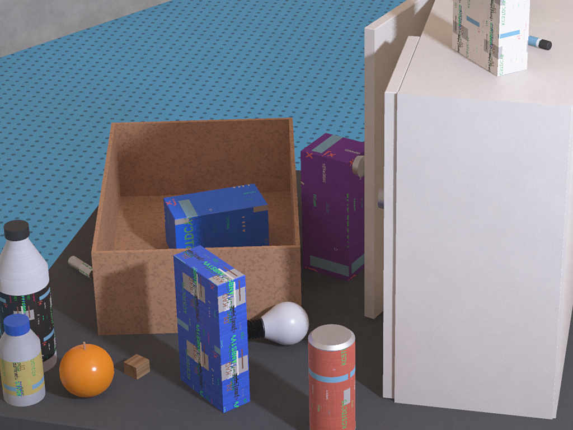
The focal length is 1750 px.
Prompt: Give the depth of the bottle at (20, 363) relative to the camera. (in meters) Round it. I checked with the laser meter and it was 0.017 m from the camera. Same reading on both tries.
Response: I think there's been a mix-up: it looks like 2.1 m, not 0.017 m.

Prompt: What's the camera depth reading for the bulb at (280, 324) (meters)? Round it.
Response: I'd say 2.2 m.

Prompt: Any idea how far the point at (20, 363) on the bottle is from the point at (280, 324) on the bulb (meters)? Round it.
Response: It's about 0.3 m.

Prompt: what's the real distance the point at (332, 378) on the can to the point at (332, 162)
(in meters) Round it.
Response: Roughly 0.4 m.

